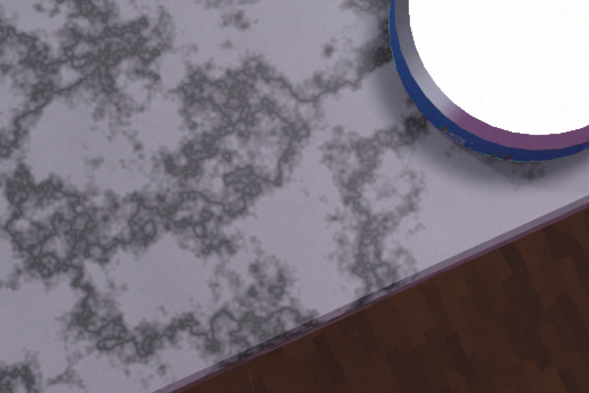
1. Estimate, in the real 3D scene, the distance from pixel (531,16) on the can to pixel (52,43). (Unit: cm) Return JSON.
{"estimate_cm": 14.8}
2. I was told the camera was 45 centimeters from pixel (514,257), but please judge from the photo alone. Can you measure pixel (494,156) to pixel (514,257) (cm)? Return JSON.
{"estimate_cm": 78.6}
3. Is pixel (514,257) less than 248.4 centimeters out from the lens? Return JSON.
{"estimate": true}
